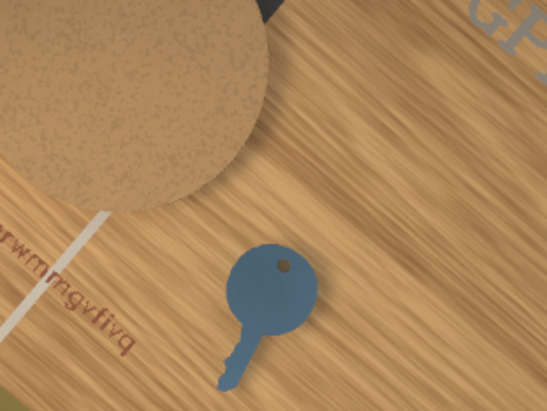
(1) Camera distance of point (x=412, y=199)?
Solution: 0.288 m
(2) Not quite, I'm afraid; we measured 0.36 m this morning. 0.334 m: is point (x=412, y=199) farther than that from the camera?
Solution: Yep
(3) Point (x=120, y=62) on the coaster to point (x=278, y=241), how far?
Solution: 0.086 m
